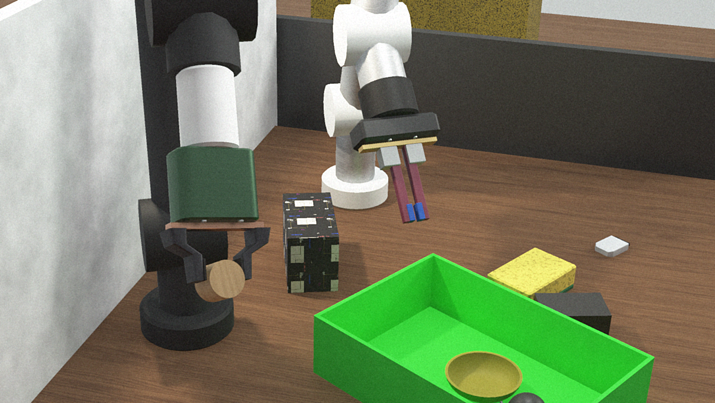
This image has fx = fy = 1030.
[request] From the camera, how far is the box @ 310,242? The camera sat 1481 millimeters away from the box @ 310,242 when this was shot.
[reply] 1481 millimeters.
